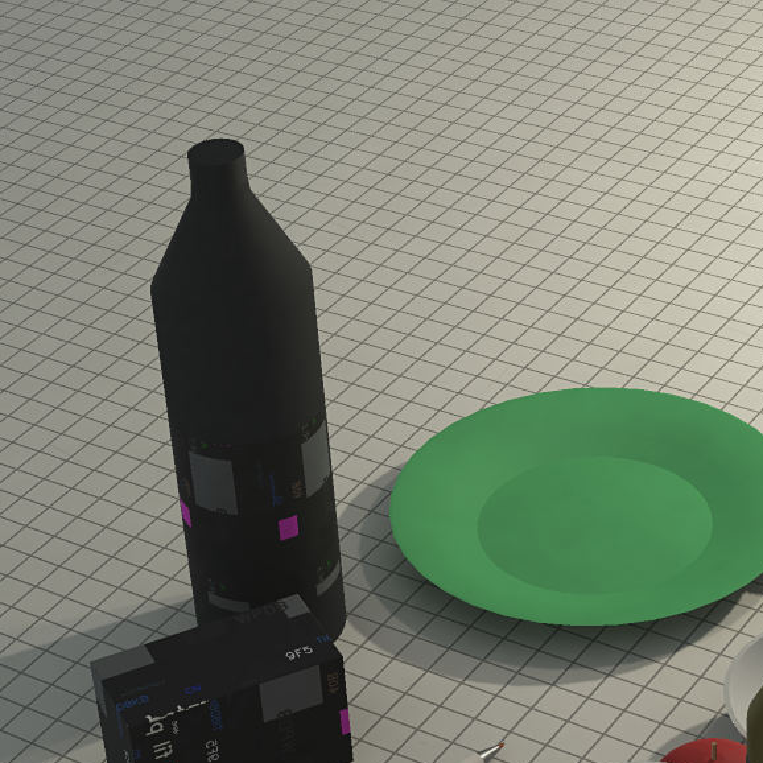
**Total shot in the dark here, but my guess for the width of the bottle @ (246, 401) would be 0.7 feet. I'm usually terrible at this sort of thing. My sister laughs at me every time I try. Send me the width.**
0.3 feet

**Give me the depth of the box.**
4.6 feet

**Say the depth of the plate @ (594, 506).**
5.4 feet

